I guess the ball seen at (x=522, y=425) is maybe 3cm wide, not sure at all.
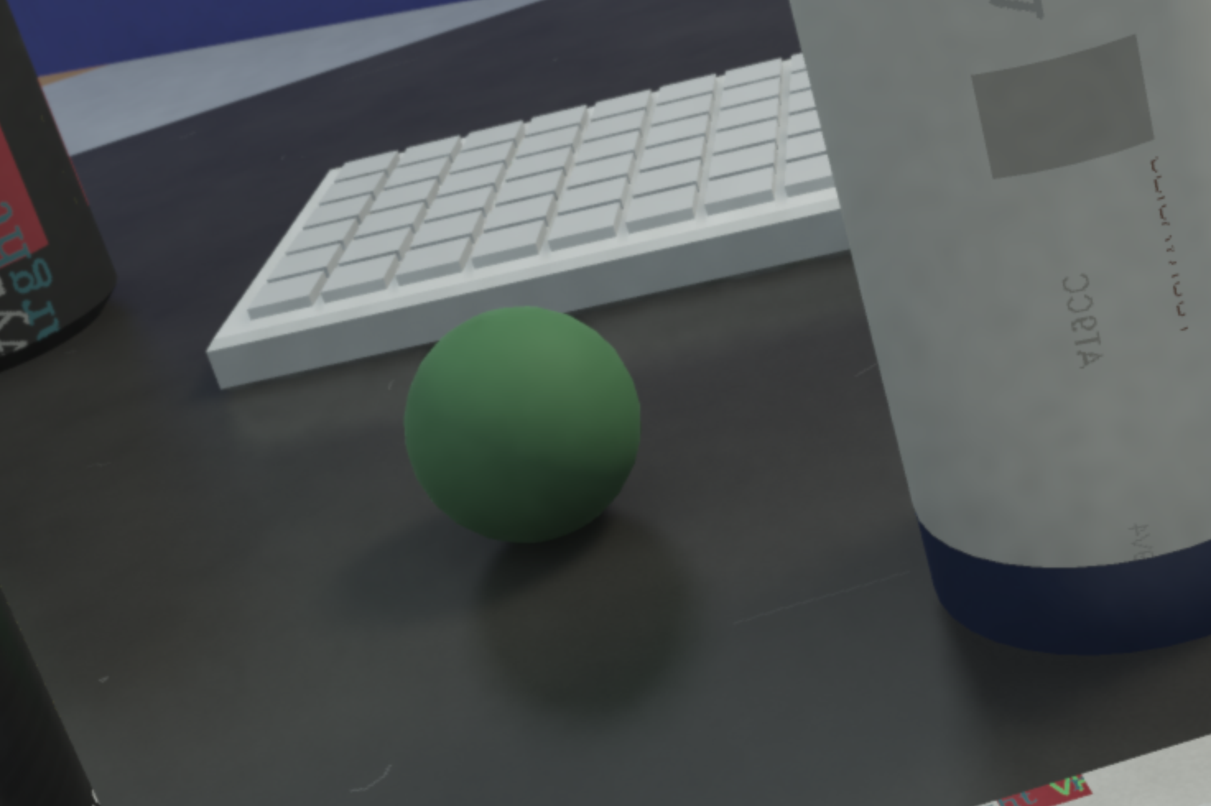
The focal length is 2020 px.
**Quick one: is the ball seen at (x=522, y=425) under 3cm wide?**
Nope

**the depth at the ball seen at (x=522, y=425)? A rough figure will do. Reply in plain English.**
Approximately 35cm.

